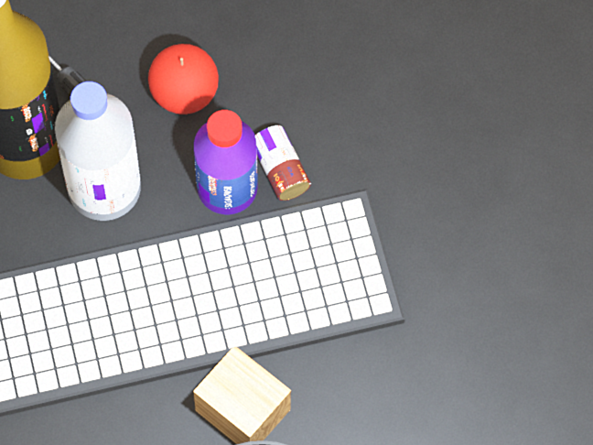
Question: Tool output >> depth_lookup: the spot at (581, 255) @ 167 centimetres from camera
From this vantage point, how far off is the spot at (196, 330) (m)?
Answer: approximately 1.63 metres

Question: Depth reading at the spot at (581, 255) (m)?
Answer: 1.67 metres

